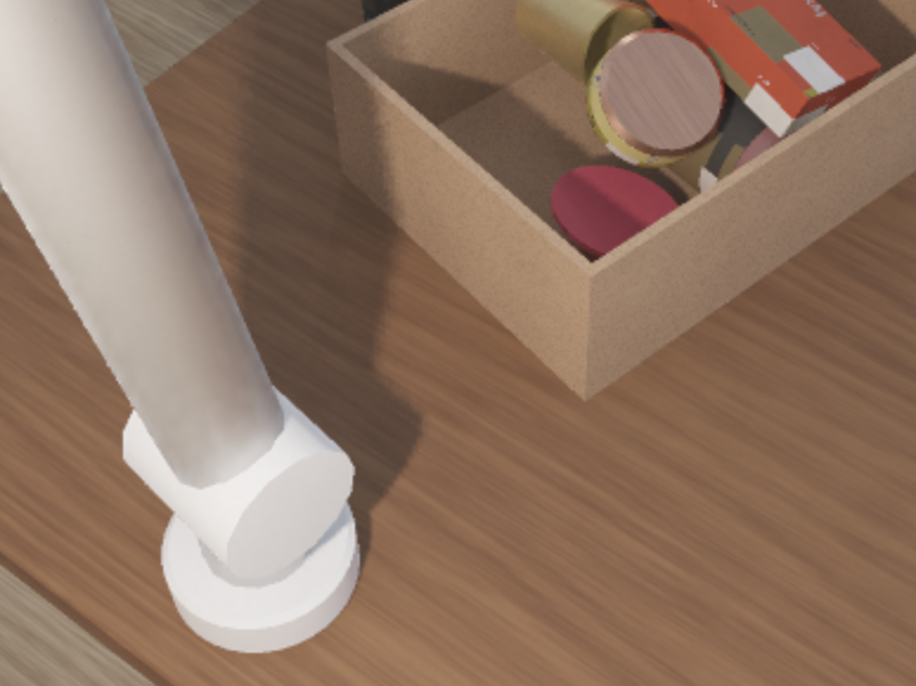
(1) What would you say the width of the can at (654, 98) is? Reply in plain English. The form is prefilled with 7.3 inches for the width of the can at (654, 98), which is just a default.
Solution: The width of the can at (654, 98) is 3.5 inches.
